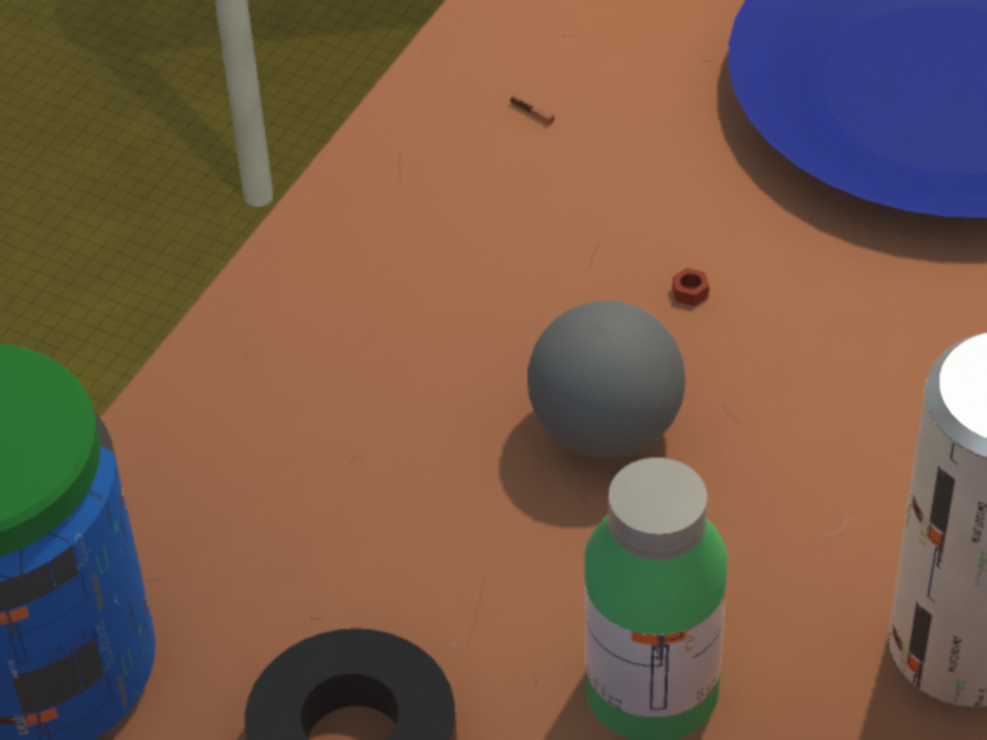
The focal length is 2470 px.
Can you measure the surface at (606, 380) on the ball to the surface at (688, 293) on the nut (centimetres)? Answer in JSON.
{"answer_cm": 9.8}

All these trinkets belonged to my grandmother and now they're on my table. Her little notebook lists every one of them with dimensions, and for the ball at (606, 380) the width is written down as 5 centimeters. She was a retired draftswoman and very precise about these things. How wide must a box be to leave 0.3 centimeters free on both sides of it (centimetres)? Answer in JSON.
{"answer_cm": 5.6}

